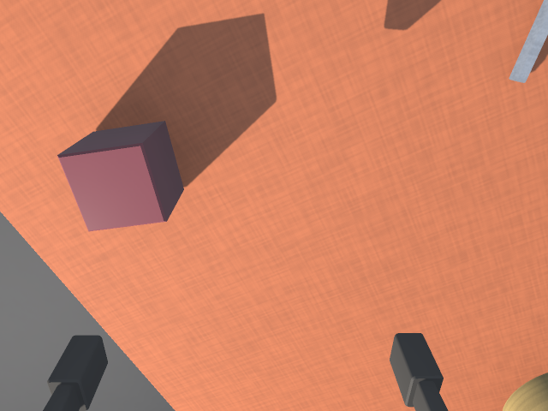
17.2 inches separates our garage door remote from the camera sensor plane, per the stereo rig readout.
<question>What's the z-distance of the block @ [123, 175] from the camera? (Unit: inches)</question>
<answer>The depth of the block @ [123, 175] is 5.6 inches.</answer>
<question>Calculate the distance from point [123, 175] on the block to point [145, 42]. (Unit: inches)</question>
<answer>The distance from point [123, 175] on the block to point [145, 42] is 2 inches.</answer>
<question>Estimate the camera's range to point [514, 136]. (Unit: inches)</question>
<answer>Seen from the camera, point [514, 136] lies at a depth of 6.4 inches.</answer>
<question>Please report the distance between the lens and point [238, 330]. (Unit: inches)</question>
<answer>The distance between the lens and point [238, 330] is 8.4 inches.</answer>
